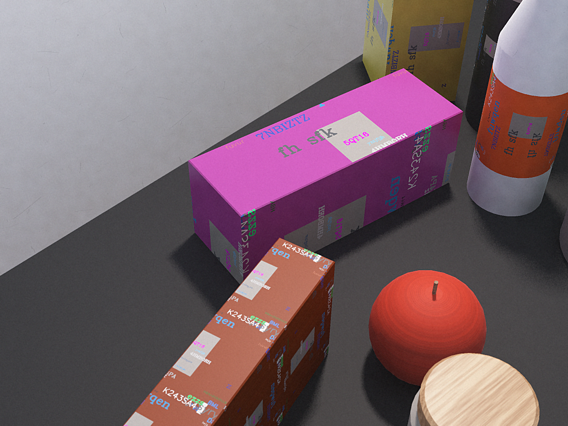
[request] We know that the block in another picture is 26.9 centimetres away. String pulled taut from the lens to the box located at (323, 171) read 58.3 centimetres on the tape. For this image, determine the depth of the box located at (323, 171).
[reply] 58.3 centimetres
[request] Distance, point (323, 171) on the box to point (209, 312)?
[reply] 12.6 centimetres
